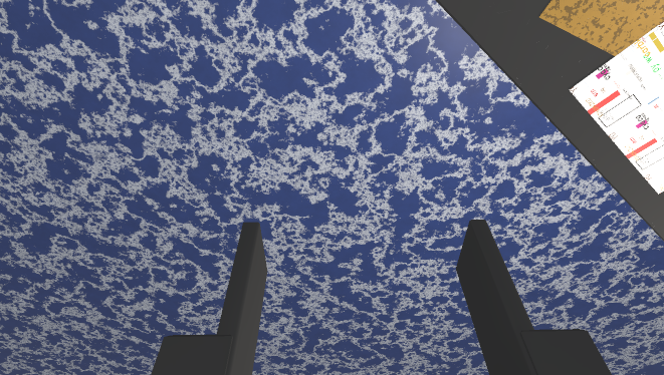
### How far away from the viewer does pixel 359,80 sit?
1.25 m

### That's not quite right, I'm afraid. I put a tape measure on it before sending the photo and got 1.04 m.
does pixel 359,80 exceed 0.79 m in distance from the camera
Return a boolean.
true

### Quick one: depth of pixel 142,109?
1.12 m

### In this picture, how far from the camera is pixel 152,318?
1.81 m

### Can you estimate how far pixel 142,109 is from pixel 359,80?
0.61 m

